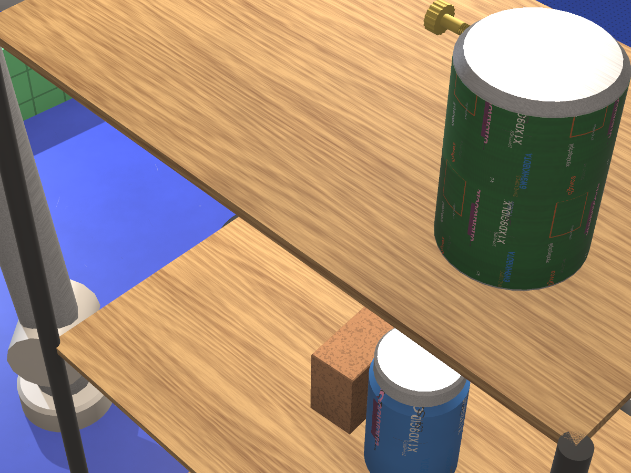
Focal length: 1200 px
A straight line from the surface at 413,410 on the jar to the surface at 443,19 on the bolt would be 9.4in long.
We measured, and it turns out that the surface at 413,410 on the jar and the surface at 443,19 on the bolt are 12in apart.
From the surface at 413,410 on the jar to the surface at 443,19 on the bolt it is 12in.
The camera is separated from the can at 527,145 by 24.5in.
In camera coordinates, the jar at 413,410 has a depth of 37.4in.
